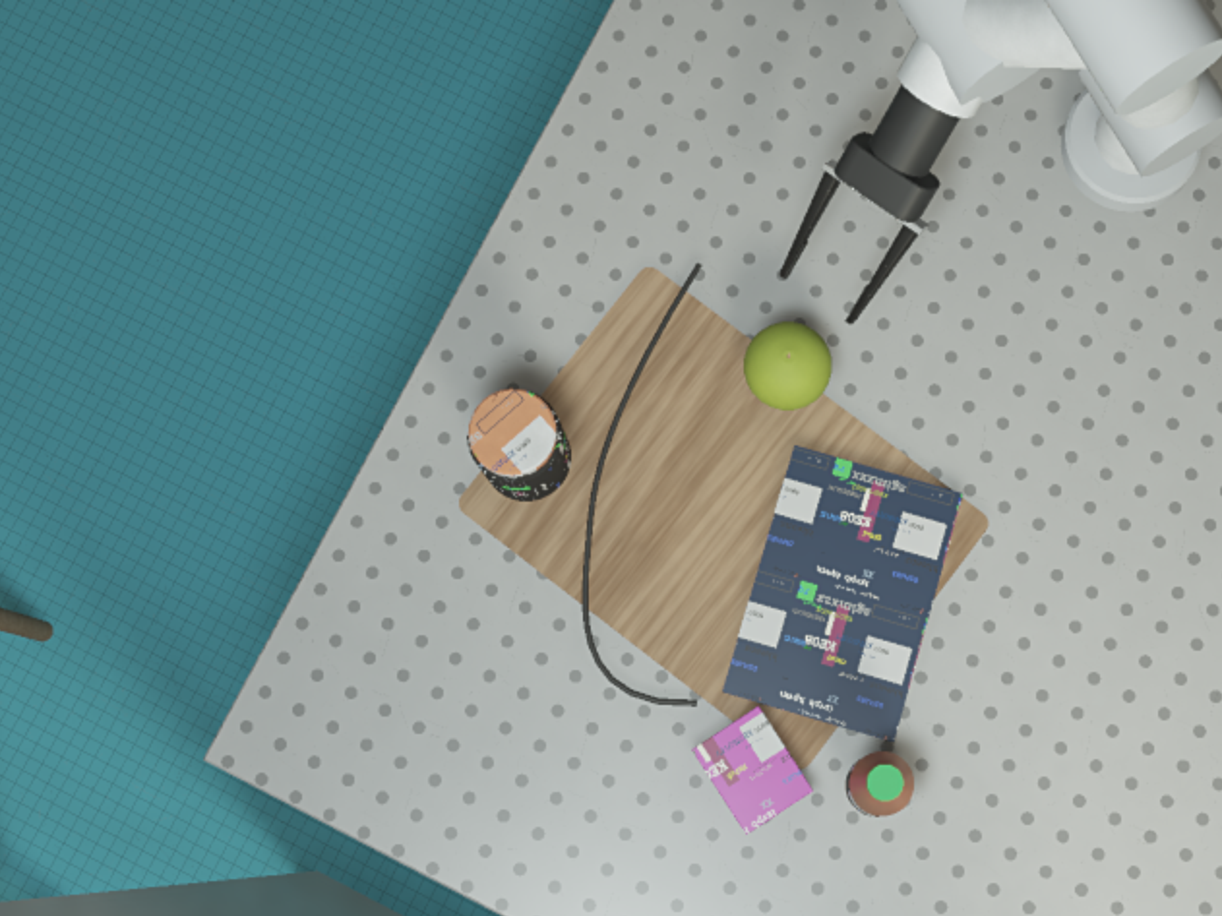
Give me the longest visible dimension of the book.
0.23m
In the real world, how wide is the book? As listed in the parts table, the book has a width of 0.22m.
0.22m
